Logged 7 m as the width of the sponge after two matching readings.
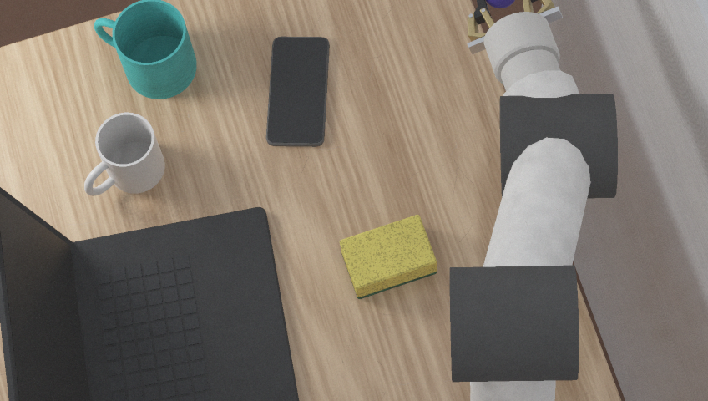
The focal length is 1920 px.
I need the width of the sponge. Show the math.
7 m can't be right, so I'll go by the picture.
Distance from the camera ≈ 222.6 cm
Edges: (379, 227), (398, 285)
Span in pixels = √((398 − 379)² + (285 − 227)²) = 61 px
True span = distance from the camera × span in pixels / focal length = 222.6 × 61 / 1920 = 7.1 cm
